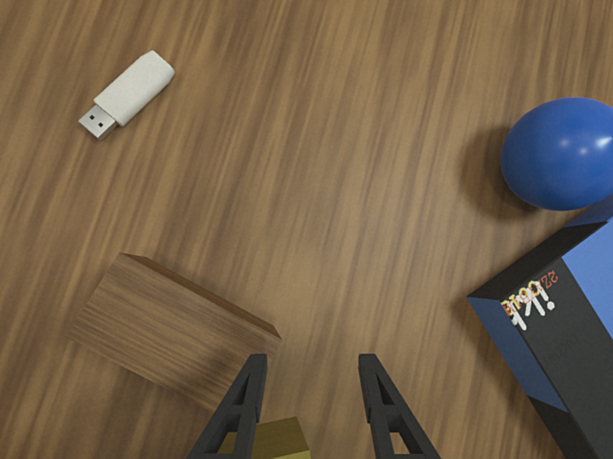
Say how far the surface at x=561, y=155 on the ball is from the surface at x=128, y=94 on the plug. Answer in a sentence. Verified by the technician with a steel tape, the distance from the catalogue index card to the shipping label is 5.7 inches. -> Measured point to point, the surface at x=561, y=155 on the ball and the surface at x=128, y=94 on the plug are 8 inches apart.
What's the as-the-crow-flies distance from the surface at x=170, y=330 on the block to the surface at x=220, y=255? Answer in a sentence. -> The surface at x=170, y=330 on the block and the surface at x=220, y=255 are 2.1 inches apart.
